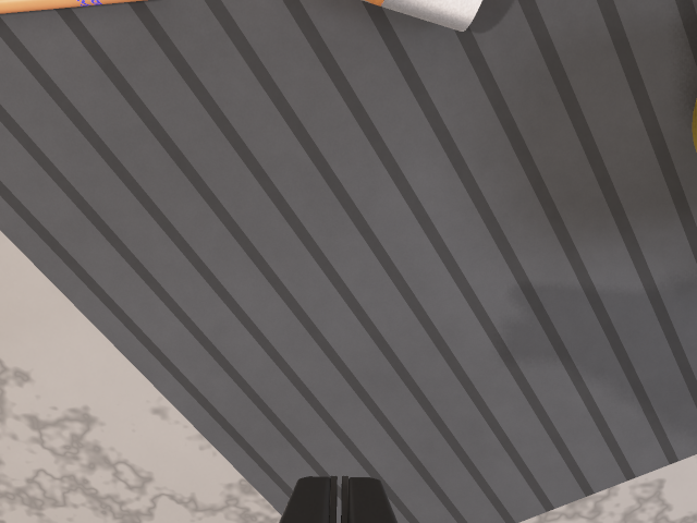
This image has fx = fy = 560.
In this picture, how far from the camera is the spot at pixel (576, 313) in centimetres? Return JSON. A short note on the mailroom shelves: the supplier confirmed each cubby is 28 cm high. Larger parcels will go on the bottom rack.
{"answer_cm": 28}
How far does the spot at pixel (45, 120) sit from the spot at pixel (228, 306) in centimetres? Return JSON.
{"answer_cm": 11}
